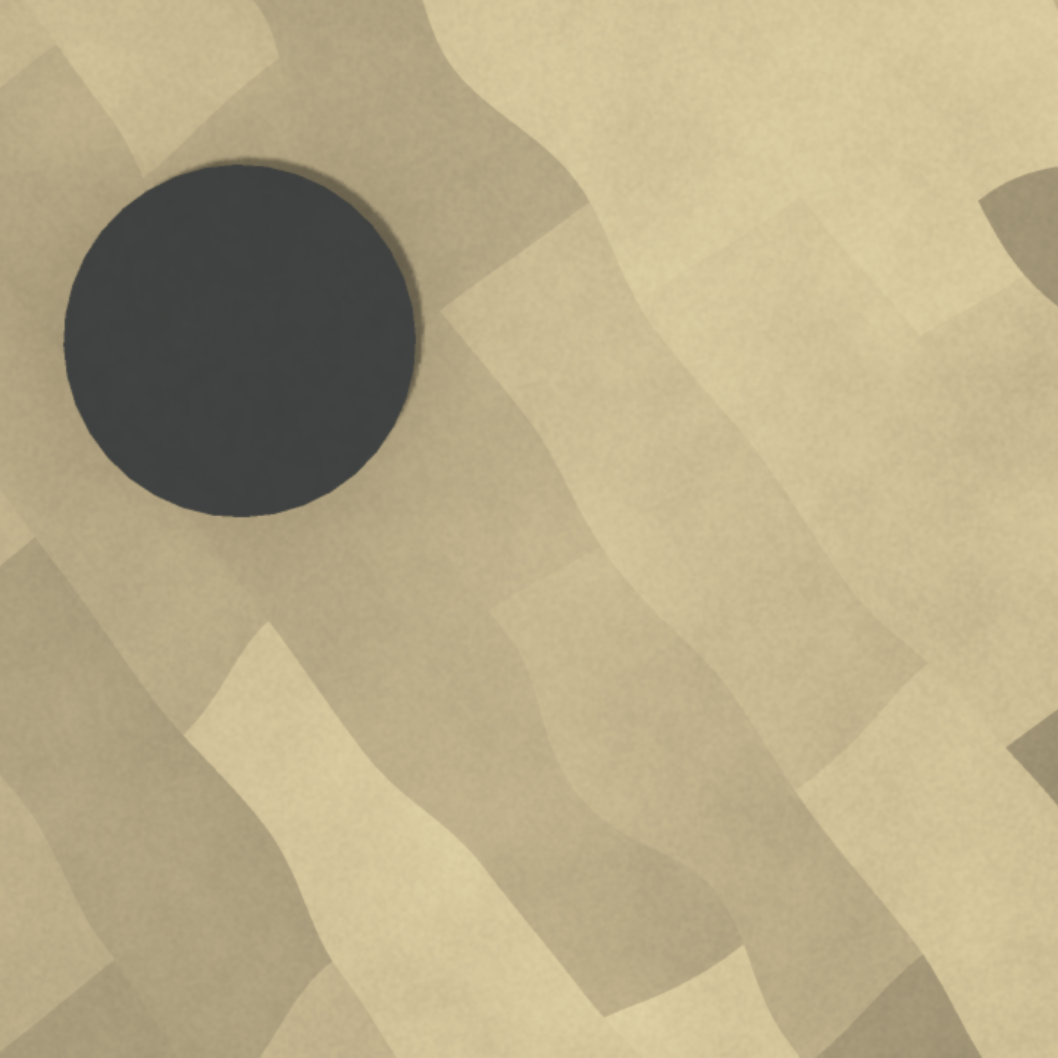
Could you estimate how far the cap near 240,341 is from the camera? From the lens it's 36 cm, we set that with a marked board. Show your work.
Distance from the camera: about 36.0 cm (from the question)
There's nothing to calculate: the depth is 36.0 cm.
